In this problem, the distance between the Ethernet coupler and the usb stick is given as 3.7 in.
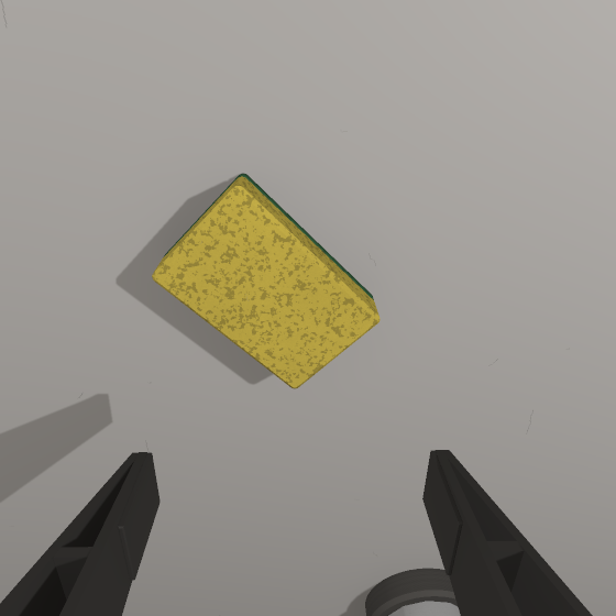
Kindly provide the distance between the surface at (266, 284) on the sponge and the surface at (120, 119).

Just about 3.8 in.

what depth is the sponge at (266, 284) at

The depth is 8.5 in.

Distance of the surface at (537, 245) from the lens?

Looks like 9.4 in.

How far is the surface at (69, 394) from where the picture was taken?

About 10.8 in from the camera.

